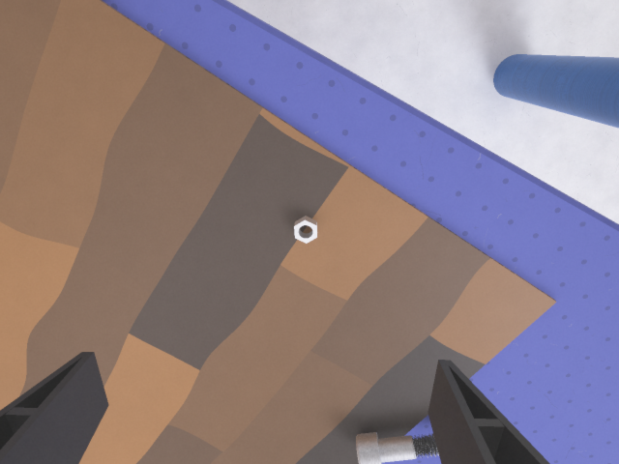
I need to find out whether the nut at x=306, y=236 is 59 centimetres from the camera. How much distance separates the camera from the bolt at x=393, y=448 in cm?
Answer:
About 21.3 centimetres
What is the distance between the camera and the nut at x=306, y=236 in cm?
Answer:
About 17.2 centimetres
